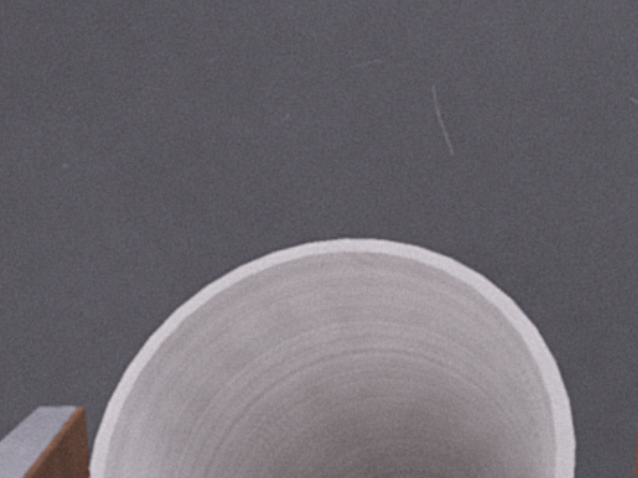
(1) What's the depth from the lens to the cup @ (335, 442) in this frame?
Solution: 22.8 centimeters
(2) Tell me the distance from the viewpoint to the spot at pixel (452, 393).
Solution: 20.2 centimeters
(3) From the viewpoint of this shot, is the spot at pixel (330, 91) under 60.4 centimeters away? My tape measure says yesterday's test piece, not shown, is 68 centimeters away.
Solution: yes
